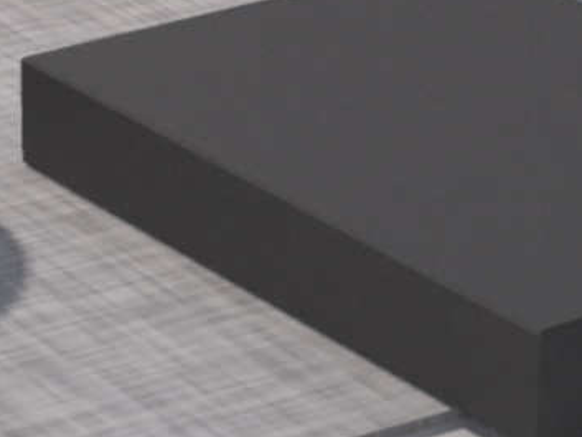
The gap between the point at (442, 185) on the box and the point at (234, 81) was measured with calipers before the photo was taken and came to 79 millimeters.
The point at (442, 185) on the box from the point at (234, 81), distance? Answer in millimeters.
79 millimeters.
